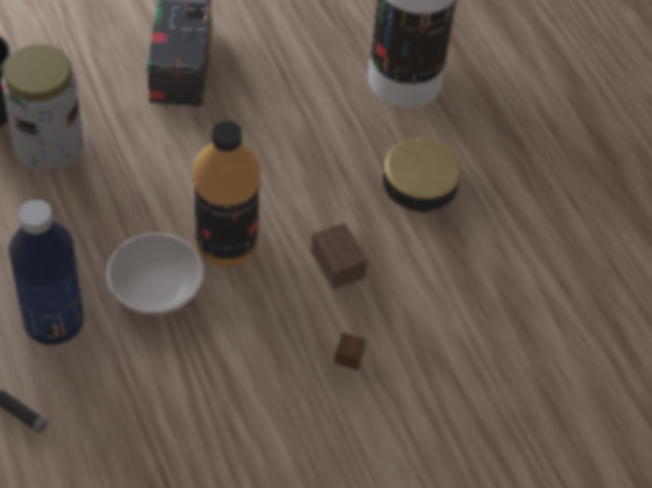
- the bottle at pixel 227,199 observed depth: 1.45m
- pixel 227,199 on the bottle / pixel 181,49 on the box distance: 0.27m
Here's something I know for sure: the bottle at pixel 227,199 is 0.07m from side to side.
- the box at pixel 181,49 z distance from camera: 1.81m
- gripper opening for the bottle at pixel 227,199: 0.07m
